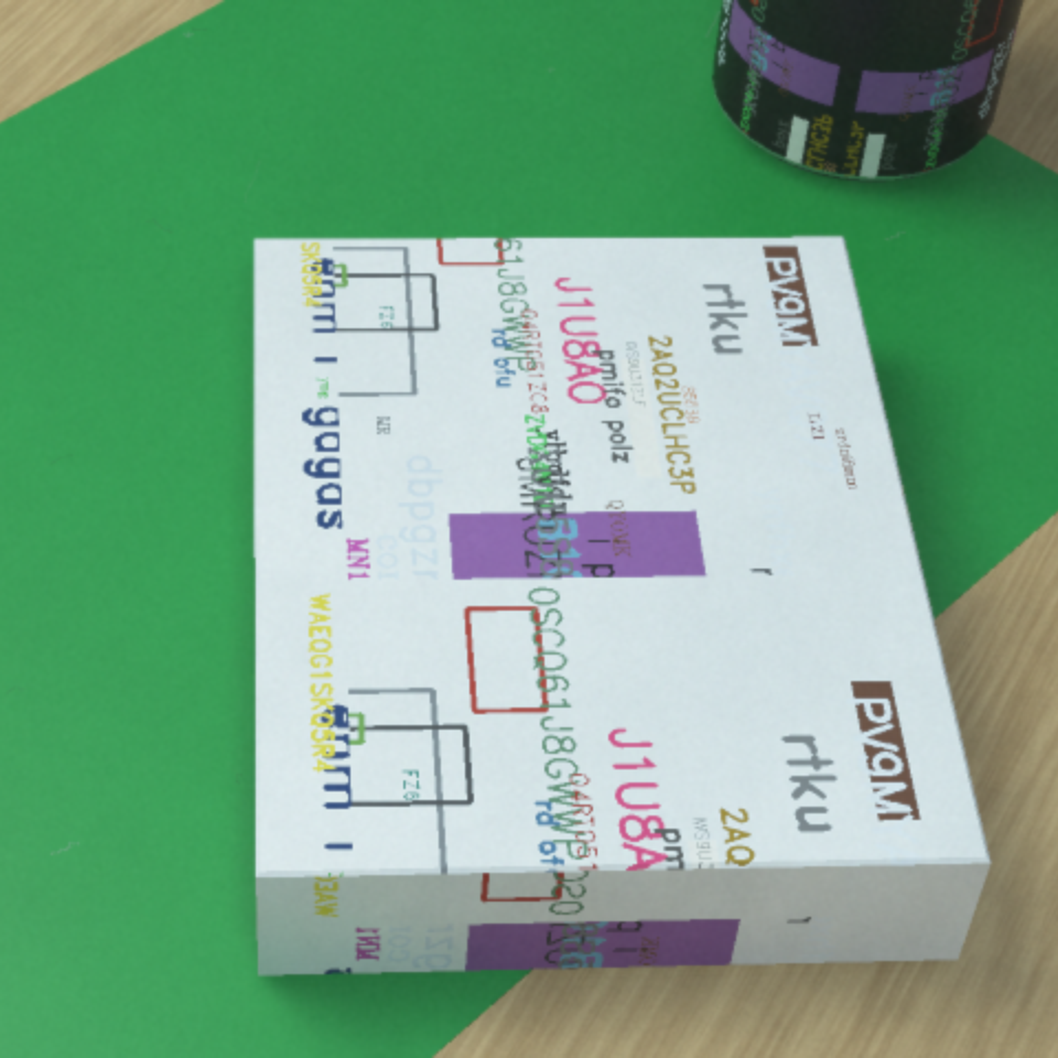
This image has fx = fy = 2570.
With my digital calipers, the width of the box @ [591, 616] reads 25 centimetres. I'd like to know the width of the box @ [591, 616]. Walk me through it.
Real size = 25.0 cm (as stated)
Answer: 25.0 cm
